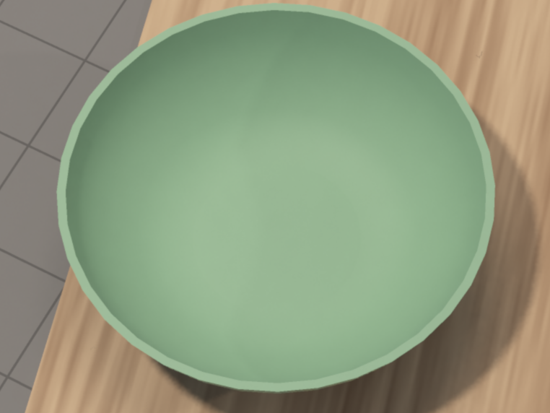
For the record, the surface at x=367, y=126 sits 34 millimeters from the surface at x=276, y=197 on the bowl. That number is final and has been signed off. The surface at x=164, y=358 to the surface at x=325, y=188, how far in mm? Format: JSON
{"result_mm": 86}
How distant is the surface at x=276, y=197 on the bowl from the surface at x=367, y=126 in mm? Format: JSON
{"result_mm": 34}
